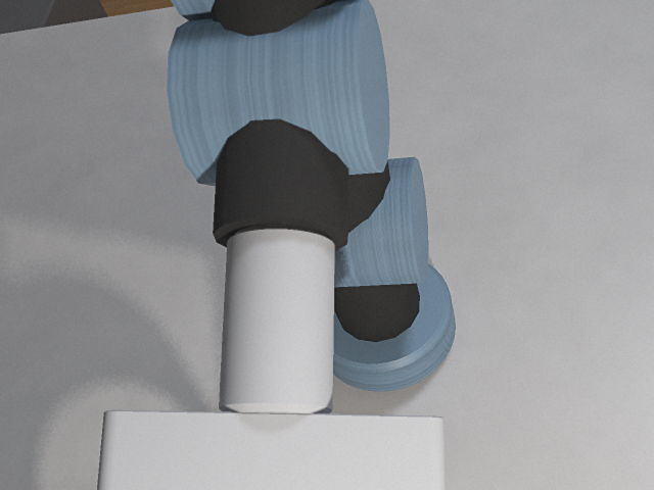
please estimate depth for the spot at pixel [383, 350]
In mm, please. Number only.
578

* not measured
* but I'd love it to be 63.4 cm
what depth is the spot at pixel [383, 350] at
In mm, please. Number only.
578

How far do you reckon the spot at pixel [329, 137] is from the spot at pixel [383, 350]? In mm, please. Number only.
249

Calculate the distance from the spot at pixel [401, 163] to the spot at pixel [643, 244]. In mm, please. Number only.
228

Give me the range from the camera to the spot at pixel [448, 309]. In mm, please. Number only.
589

